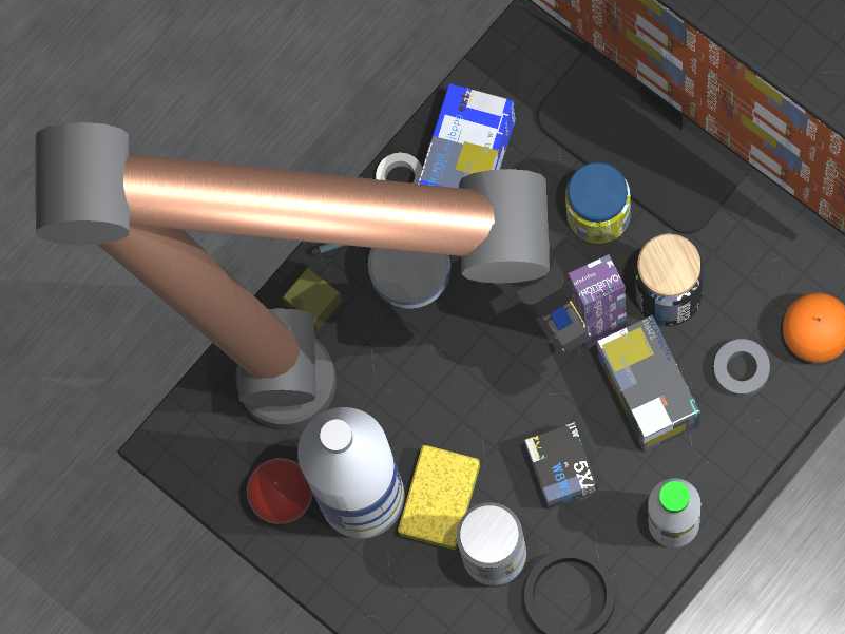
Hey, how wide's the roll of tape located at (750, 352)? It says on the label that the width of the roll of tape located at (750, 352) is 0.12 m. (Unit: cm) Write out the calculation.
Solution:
True span = 12.0 cm (as stated)
There's nothing to calculate: the width is 12.0 cm.
